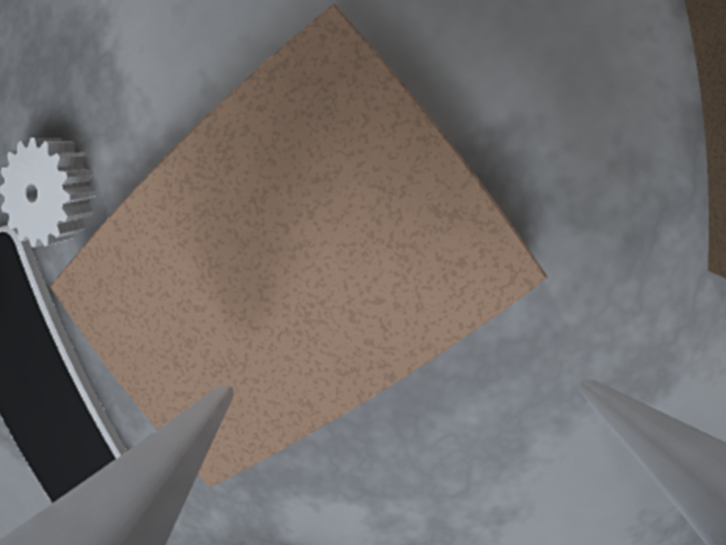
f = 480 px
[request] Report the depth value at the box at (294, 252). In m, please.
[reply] 0.129 meters
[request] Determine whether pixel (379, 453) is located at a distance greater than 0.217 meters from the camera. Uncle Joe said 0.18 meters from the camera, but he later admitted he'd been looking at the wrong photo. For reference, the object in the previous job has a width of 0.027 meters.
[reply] nope
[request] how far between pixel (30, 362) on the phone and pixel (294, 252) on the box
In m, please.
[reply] 0.144 meters
